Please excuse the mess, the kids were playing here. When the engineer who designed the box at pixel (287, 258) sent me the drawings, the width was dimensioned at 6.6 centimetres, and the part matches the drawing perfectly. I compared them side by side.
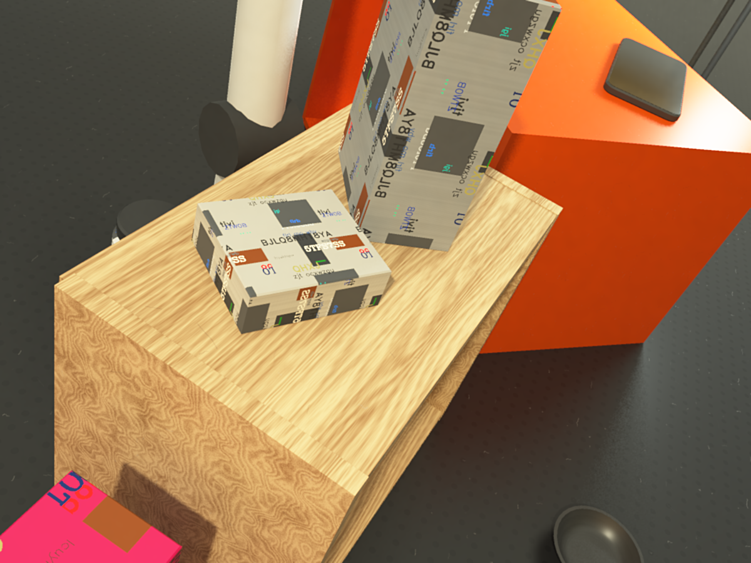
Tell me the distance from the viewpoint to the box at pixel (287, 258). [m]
0.283
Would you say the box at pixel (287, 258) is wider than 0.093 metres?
no
